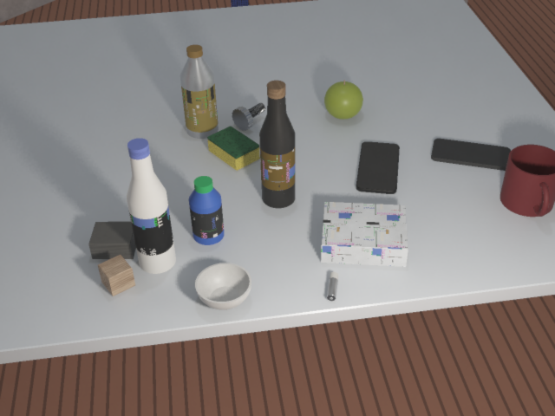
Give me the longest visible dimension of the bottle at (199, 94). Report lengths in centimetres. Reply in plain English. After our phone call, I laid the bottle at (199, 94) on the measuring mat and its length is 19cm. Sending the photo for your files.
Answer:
19cm.
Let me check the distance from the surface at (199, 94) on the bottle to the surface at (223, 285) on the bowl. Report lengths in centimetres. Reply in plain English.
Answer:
43.8cm
